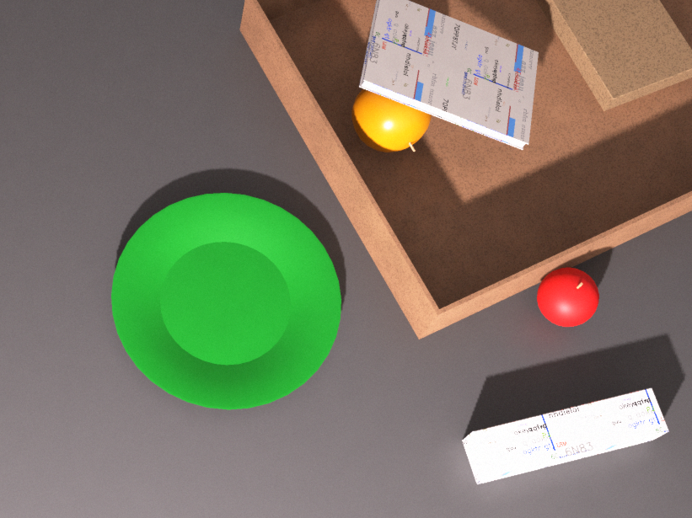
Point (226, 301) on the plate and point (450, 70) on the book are 13.1 in apart.
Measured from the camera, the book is 48.2 in away.
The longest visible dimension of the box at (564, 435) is 7.6 in.
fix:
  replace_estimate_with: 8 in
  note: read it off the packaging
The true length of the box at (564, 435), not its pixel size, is 8 in.
